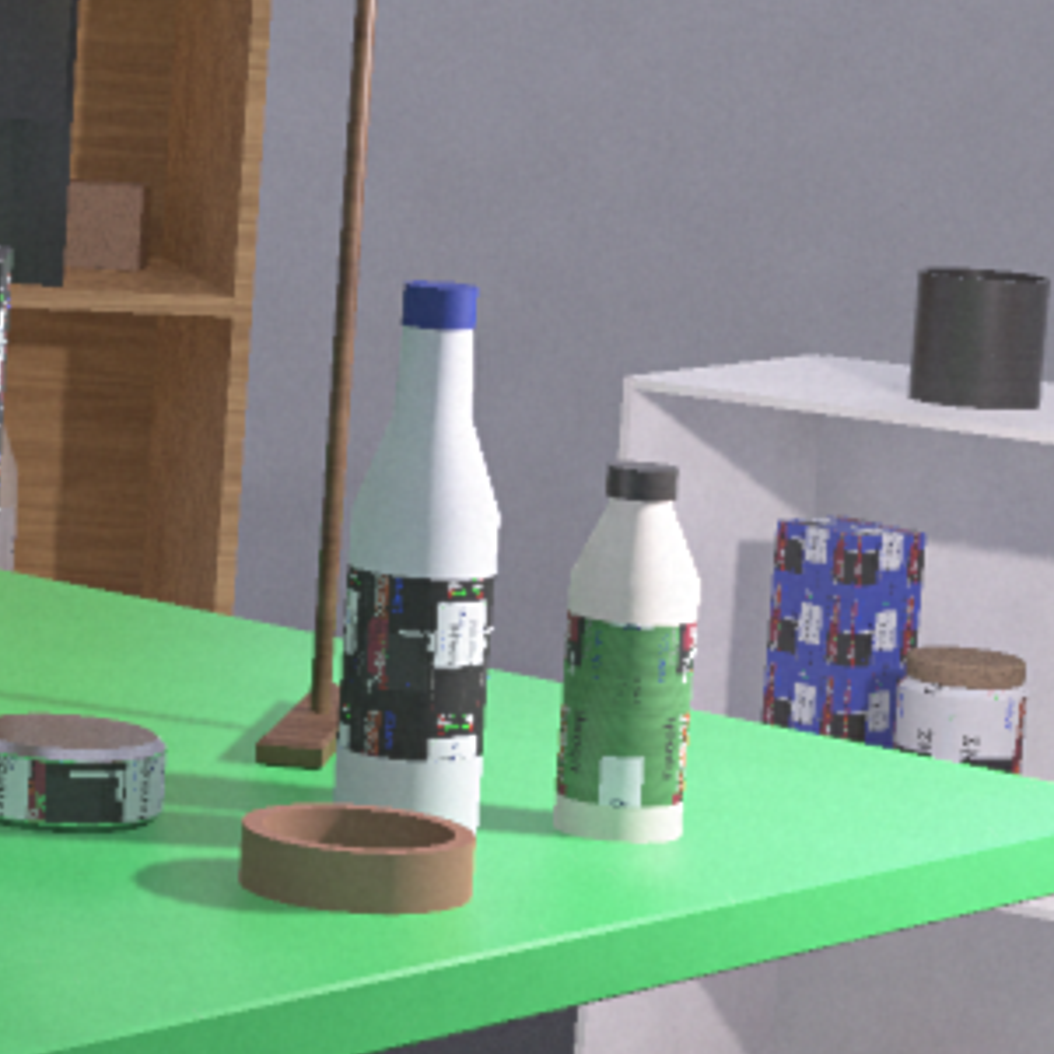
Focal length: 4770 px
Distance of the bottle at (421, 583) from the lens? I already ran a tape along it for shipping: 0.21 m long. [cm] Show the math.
True span = 21.0 cm (given)
Endpoints: (405, 806), (440, 281)
Apparent span = sqrt((440 - 405)**2 + (806 - 281)**2) = 526 px
Distance = focal length * true span / apparent span = 4770 * 21.0 / 526 = 190.4 cm
